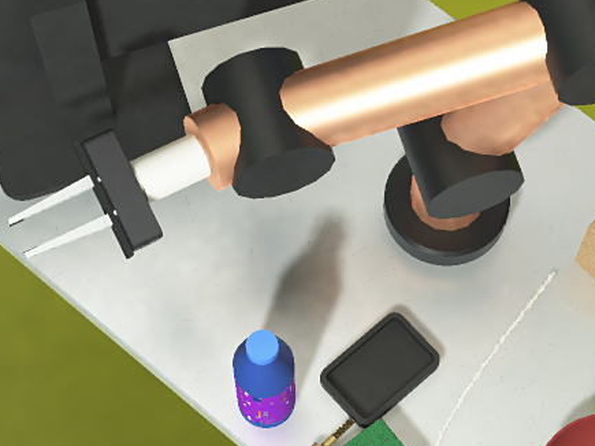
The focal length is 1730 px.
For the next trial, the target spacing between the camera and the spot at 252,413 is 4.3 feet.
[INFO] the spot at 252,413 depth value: 5.6 feet
